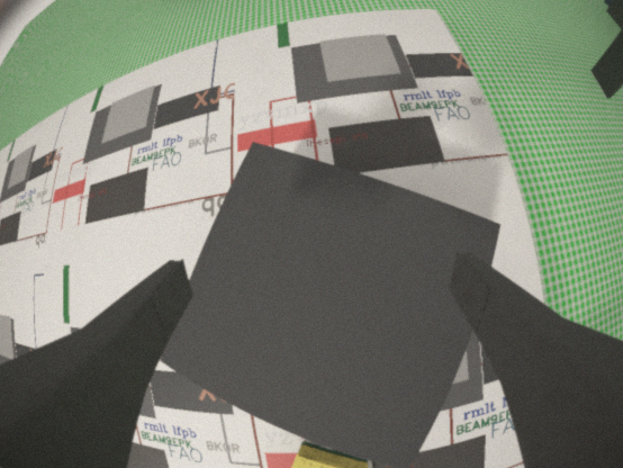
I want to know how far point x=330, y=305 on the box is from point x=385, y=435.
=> 8.3 centimeters
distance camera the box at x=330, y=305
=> 15.6 centimeters
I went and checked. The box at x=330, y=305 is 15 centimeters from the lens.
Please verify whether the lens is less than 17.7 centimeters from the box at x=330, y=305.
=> yes
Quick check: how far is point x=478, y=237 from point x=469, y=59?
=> 117.4 centimeters
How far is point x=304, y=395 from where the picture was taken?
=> 14.1 centimeters
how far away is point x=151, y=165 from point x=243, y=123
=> 10.6 centimeters
